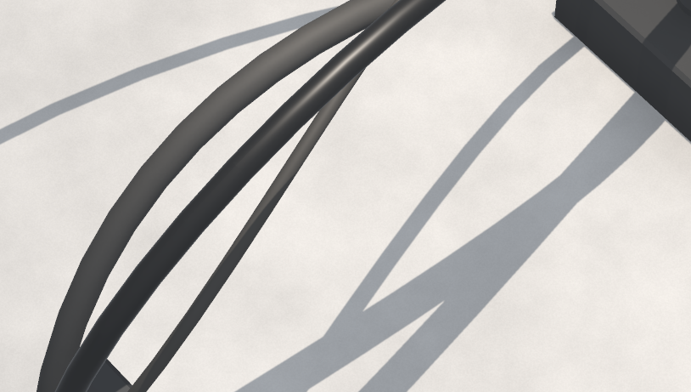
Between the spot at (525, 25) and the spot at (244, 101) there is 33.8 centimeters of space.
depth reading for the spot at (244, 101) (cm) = 106.5
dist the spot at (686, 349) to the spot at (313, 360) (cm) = 16.3
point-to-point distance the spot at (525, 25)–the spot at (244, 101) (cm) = 33.8
